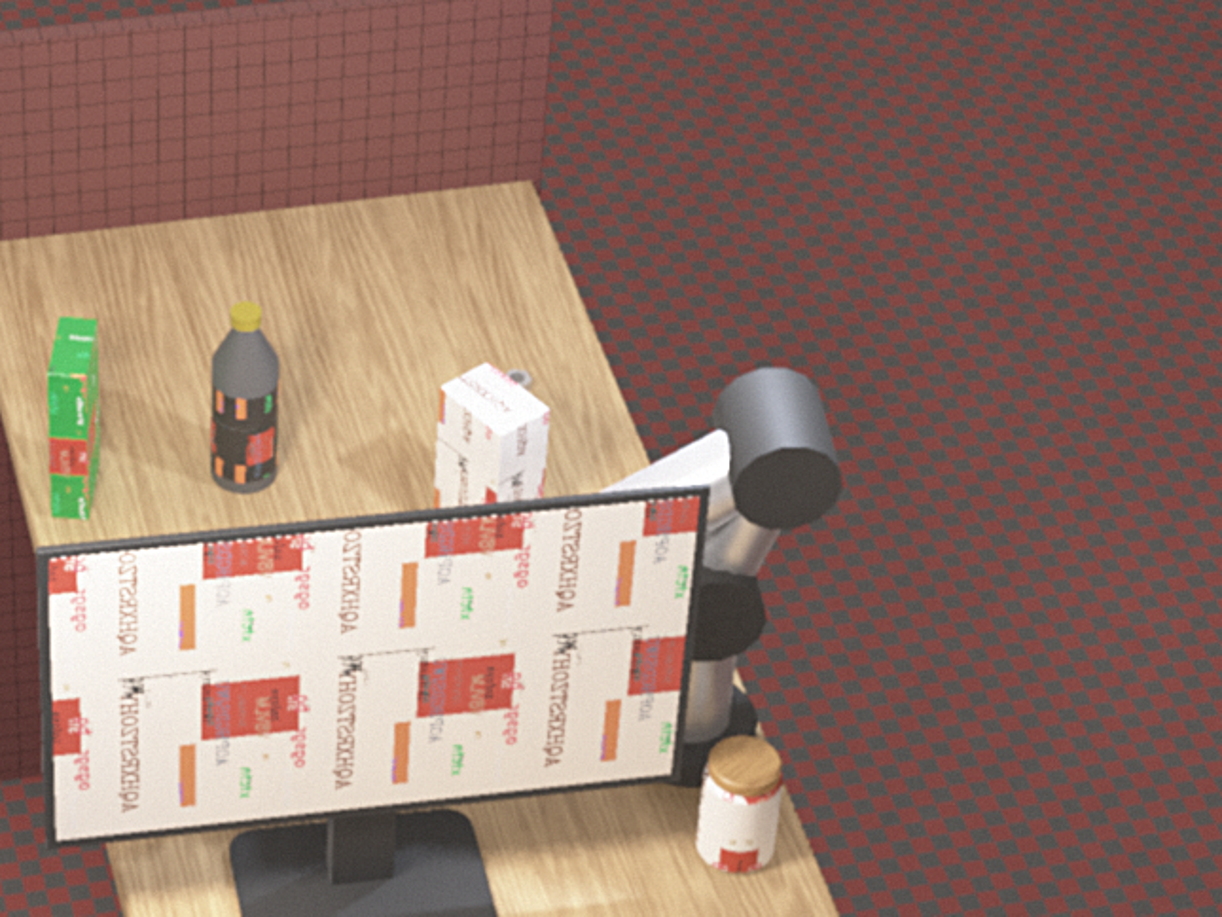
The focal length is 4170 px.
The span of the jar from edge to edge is 0.07 m.
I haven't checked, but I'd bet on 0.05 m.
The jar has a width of 0.07 m.
